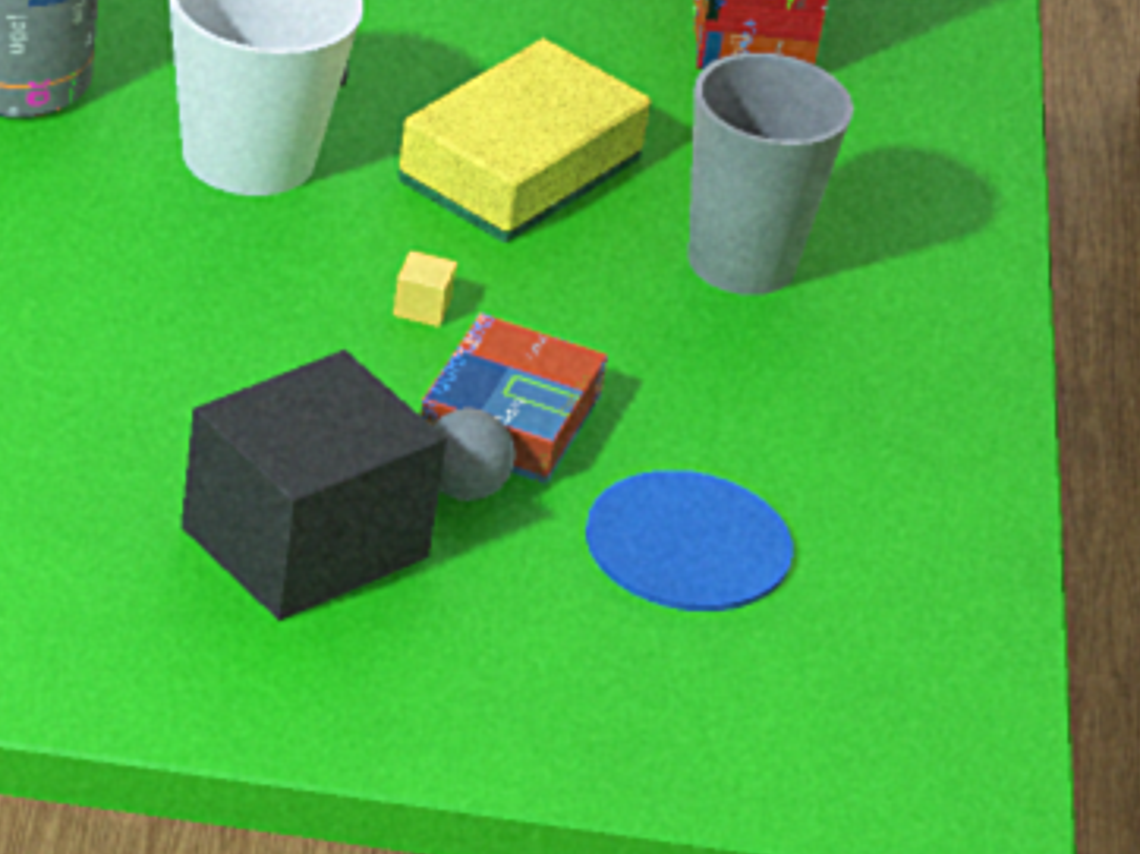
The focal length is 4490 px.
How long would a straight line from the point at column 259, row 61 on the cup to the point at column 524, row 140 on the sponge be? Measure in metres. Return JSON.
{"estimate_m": 0.14}
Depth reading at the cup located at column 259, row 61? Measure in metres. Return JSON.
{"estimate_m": 2.05}
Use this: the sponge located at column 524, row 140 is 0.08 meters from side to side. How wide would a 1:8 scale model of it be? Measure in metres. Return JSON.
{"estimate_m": 0.01}
